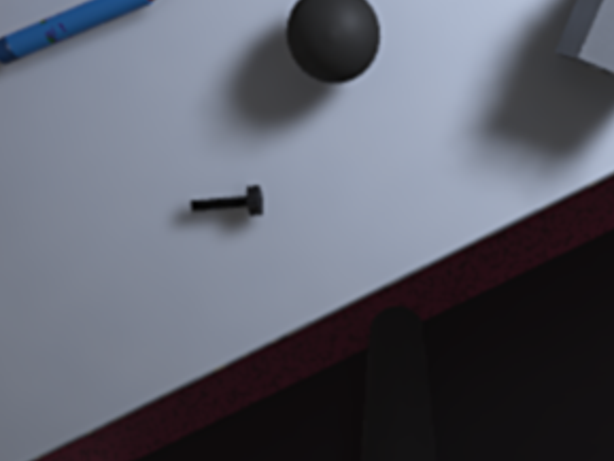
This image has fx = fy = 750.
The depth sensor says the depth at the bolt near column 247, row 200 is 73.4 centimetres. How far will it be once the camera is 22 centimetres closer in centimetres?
51.4
